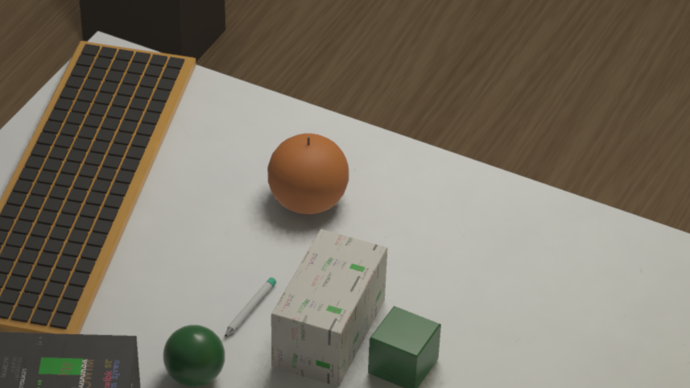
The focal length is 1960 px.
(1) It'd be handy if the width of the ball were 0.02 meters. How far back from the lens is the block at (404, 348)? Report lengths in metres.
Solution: About 1.76 meters
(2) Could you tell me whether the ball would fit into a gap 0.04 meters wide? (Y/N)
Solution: N
